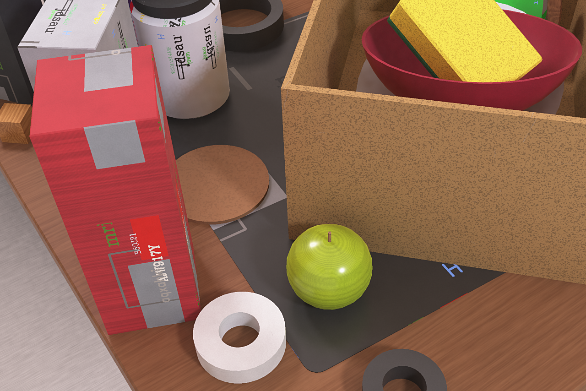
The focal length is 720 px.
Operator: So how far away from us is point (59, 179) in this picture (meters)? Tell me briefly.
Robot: Maybe 0.453 meters.
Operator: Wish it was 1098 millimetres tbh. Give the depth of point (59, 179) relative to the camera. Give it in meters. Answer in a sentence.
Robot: It's about 0.453 meters away.
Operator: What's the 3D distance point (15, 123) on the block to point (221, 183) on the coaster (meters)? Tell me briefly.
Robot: Close to 0.222 meters.
